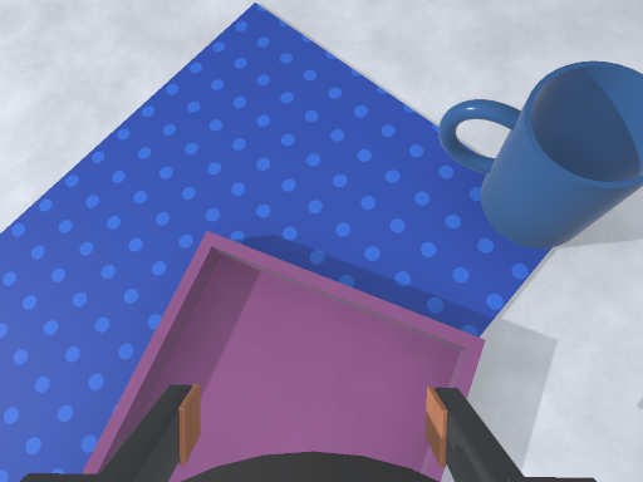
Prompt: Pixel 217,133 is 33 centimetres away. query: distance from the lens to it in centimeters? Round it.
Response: 33 centimetres

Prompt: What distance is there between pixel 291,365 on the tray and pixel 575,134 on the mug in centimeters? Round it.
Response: approximately 22 centimetres

